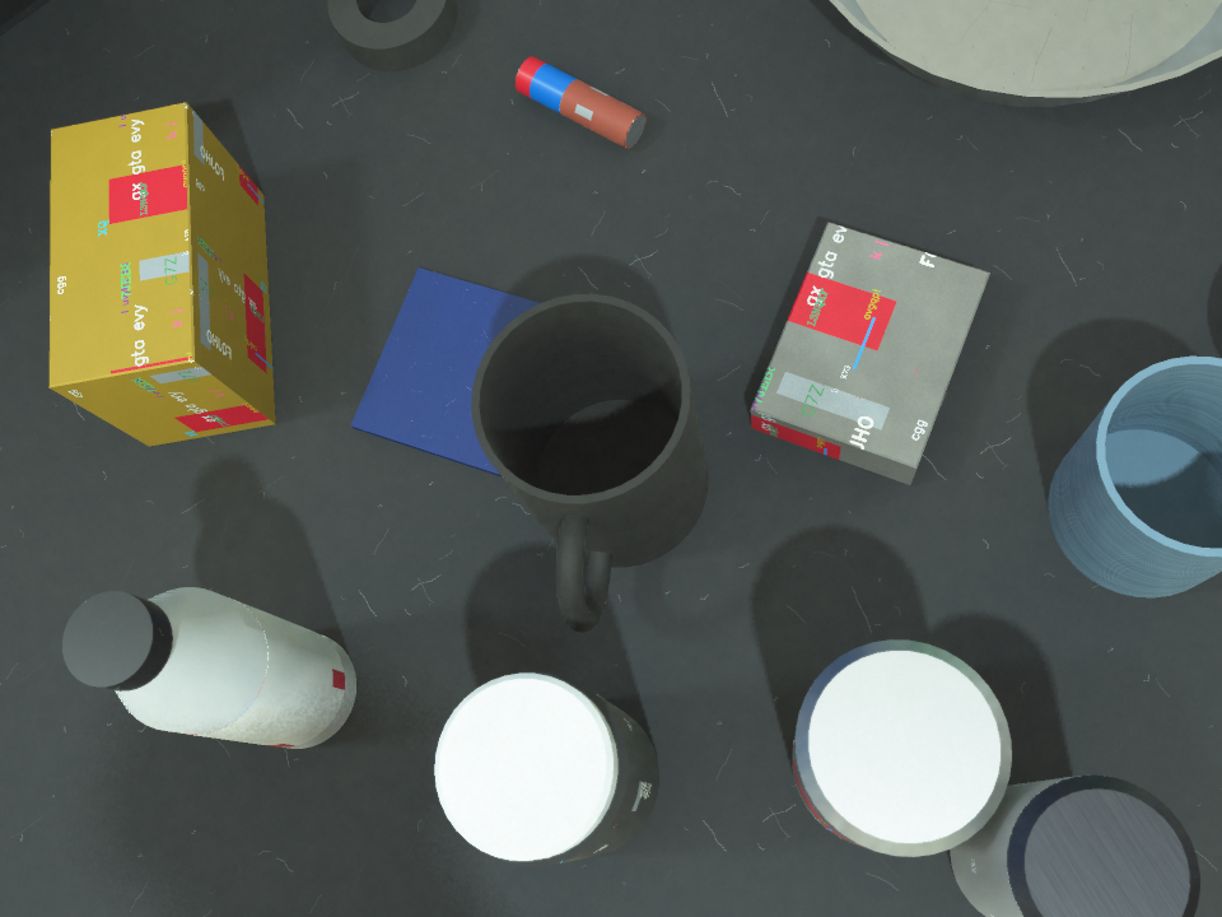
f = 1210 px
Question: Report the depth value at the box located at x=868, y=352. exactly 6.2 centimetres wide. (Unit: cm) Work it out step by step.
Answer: Actual size = 6.2 cm (as stated)
Edges: (788, 319), (950, 380)
Size in pixels = √((950 − 788)² + (380 − 319)²) = 173 px
Distance = focal length × actual size ÷ size in pixels = 1210 × 6.2 ÷ 173 = 43.4 cm
